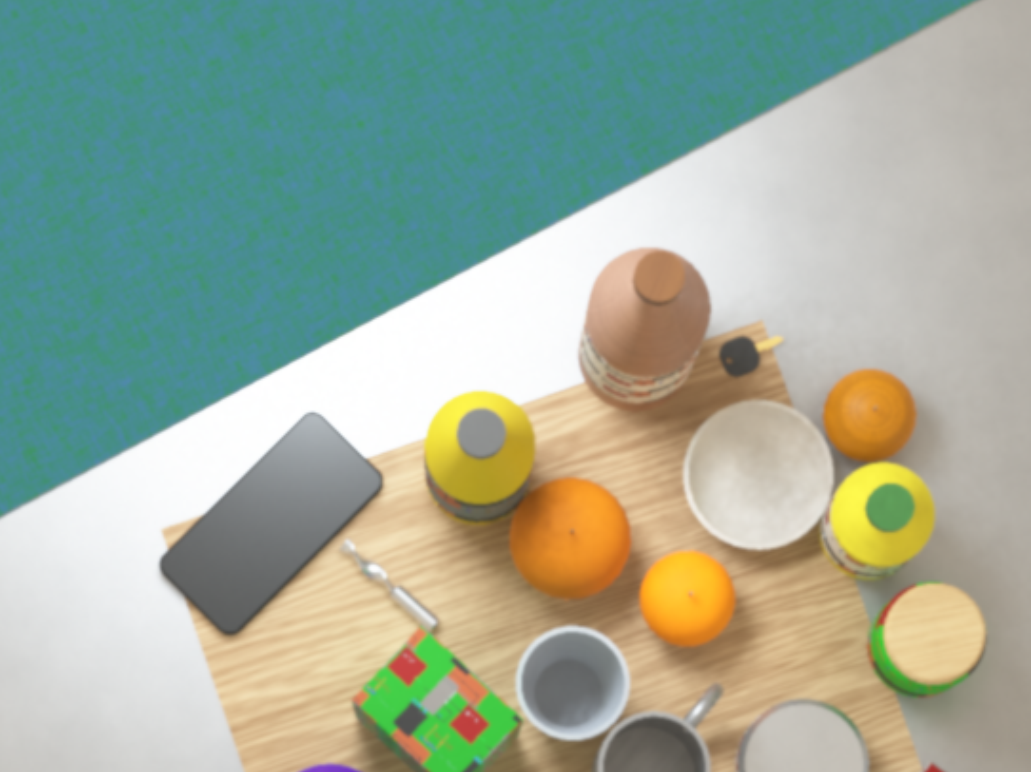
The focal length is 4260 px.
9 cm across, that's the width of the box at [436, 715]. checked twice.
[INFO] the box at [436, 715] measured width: 9 cm
